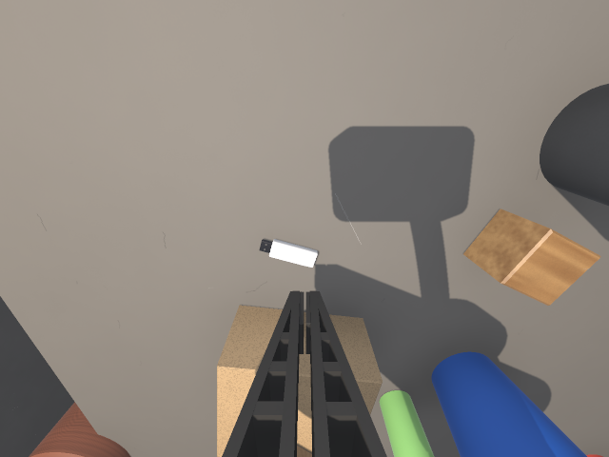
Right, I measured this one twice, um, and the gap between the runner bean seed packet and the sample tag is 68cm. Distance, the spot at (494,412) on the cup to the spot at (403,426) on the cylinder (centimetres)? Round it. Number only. 7
